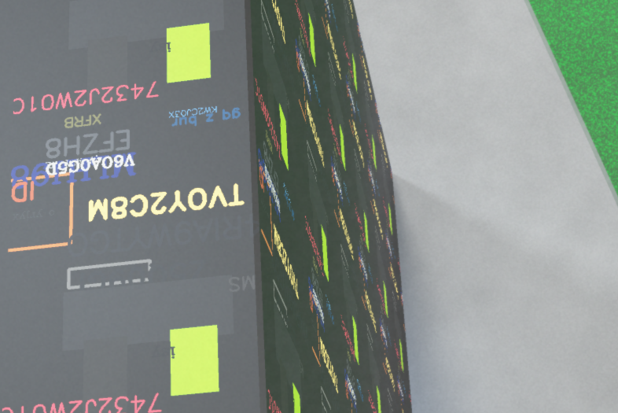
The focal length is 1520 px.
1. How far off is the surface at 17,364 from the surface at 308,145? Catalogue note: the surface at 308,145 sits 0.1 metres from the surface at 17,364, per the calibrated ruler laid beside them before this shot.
From what you told me, 0.1 metres.
